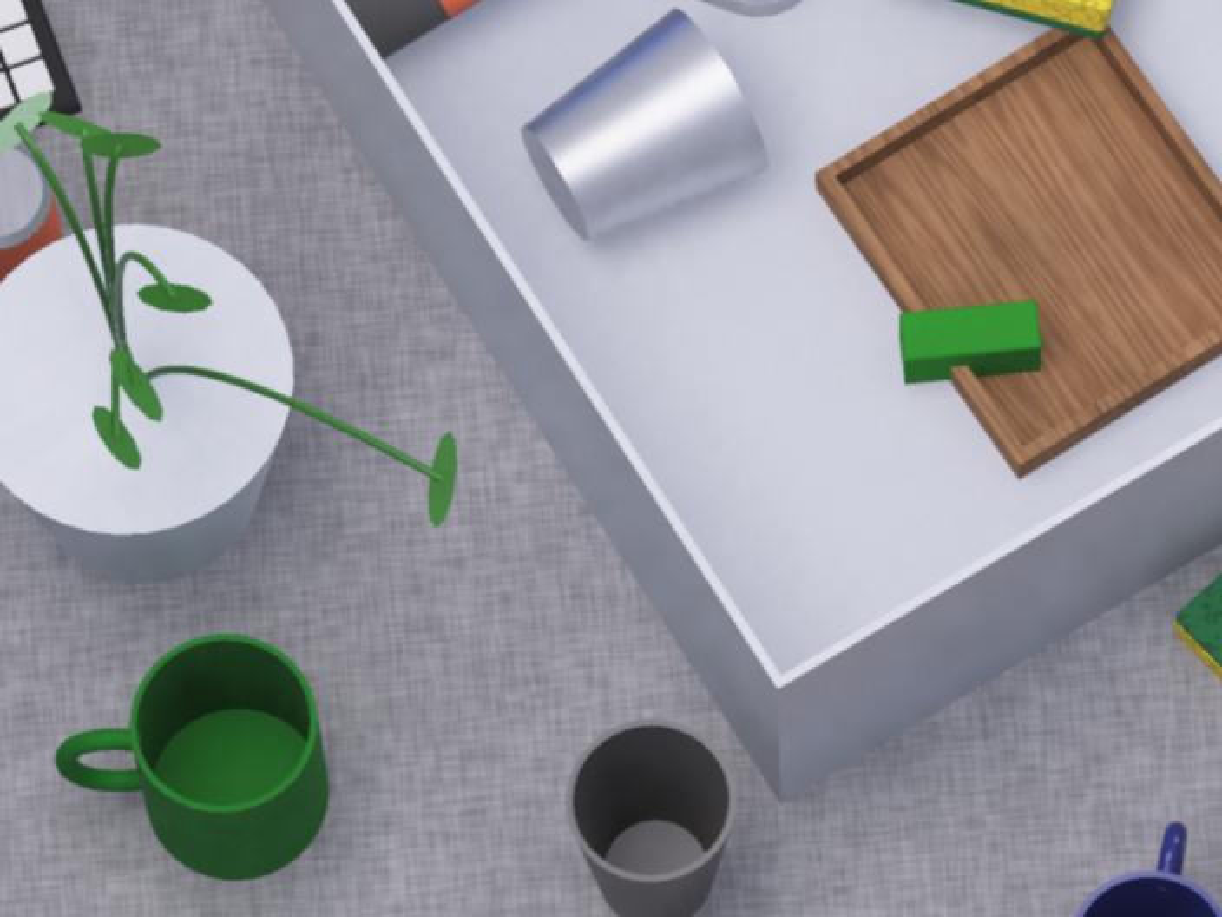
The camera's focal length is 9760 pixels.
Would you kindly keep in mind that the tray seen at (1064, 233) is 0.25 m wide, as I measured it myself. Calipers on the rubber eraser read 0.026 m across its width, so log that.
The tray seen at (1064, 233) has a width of 0.25 m.
